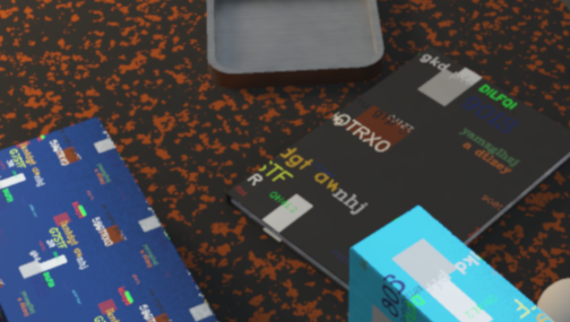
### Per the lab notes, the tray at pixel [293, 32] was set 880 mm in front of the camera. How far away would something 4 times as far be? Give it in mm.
3520 mm

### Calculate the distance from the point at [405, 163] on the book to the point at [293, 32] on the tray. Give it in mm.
approximately 150 mm

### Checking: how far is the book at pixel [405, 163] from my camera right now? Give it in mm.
approximately 781 mm

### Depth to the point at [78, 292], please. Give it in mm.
approximately 651 mm

